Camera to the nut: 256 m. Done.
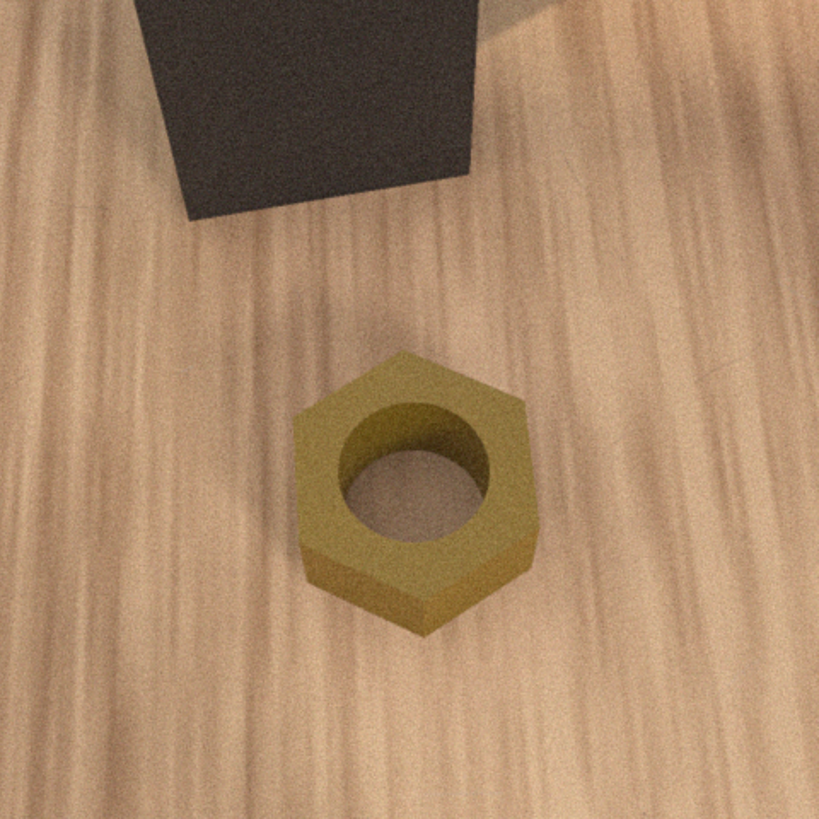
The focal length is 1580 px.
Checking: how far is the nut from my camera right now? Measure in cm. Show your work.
256 m can't be right, so I'll go by the picture.
Real span: about 3.8 cm
Edge pixels: (298, 501), (534, 485)
Span in the image = sqrt((534 - 298)^2 + (501 - 485)^2) = 237 px
Distance = focal length * real span / span in the image = 1580 * 3.8 / 237 = 25.3 cm
